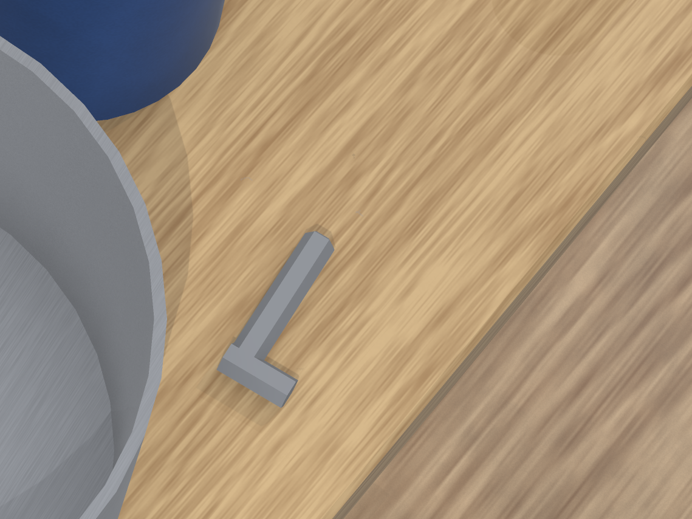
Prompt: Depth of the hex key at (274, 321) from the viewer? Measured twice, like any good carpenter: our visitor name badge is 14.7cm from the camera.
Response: roughly 74.1cm

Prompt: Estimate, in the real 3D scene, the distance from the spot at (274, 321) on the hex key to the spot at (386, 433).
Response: roughly 4.2cm

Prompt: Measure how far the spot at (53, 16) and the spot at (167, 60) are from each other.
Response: roughly 4.9cm

